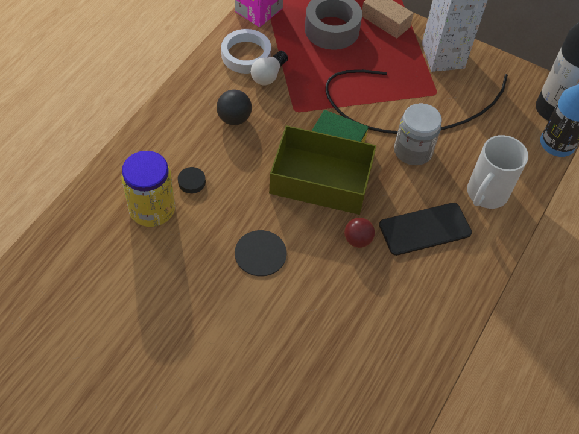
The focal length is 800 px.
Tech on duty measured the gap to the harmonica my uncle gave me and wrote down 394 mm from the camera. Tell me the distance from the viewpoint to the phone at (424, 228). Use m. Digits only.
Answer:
1.4
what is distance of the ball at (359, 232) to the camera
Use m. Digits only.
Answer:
1.34
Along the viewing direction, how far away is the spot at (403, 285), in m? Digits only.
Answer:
1.34
